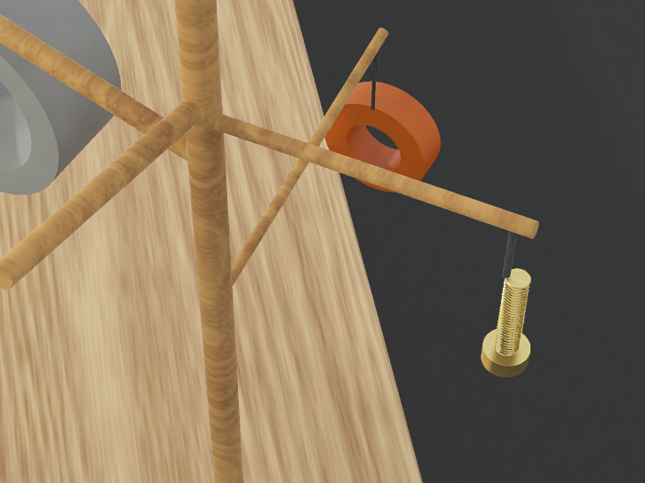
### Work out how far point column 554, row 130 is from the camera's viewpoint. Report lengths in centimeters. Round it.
229

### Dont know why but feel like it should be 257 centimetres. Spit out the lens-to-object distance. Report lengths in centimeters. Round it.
229

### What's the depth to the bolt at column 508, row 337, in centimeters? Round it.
60

